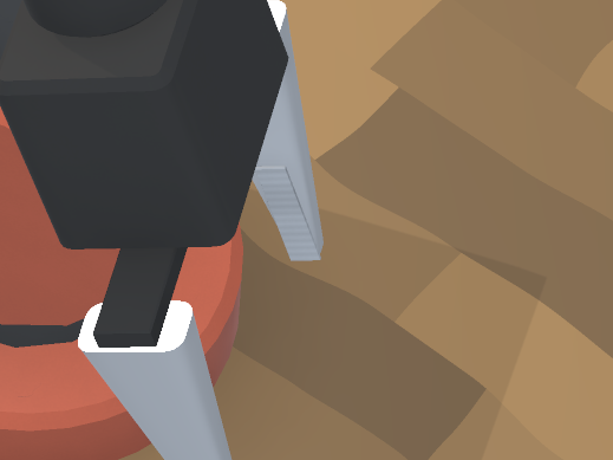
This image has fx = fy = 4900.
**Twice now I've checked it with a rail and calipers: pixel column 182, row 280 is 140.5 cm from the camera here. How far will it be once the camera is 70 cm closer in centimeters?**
That comes to 70.5 cm.

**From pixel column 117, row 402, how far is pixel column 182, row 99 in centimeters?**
Straight line: 36 cm.

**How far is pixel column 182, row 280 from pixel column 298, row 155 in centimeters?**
27.2 cm

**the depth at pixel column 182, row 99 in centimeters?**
103.1 cm.

